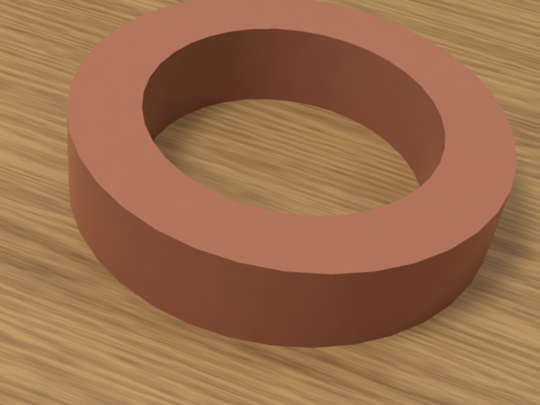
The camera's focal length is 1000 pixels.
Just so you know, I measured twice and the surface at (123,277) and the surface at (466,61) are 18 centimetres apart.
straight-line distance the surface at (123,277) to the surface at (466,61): 18 centimetres
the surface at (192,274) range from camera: 26.1 centimetres
